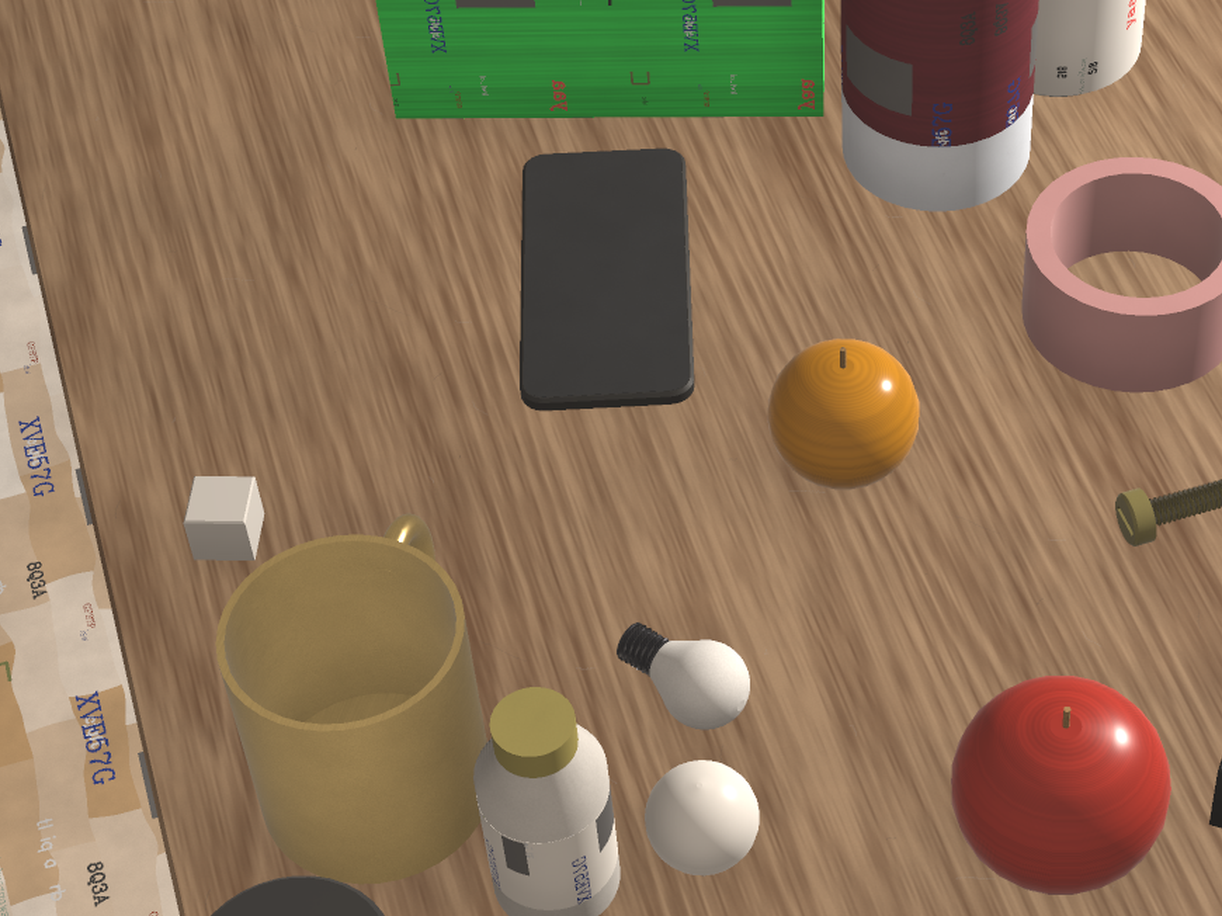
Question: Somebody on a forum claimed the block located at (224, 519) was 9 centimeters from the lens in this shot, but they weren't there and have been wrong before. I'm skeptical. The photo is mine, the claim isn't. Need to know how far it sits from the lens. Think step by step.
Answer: Physical span ≈ 3.2 cm
Endpoints: (184, 518), (263, 518)
Apparent span = 263 - 184 = 79 px
Focal length ≈ 2840 px
Distance = focal length * physical span / apparent span = 2840 * 3.2 / 79 = 115.0 cm
